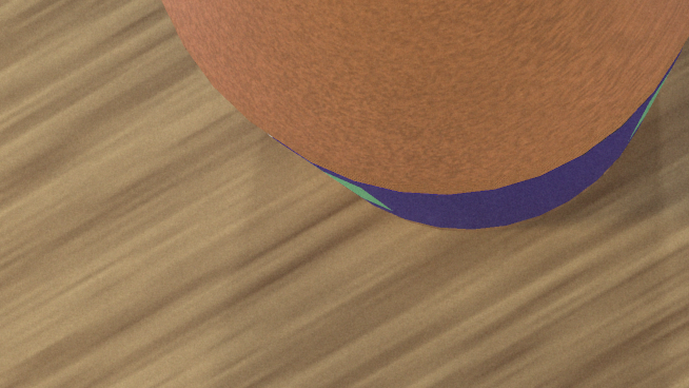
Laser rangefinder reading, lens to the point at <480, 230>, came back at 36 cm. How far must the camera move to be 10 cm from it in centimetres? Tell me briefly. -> Going by the figure you gave, it's 26 cm.
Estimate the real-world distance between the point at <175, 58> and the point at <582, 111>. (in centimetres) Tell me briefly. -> 15.6 cm
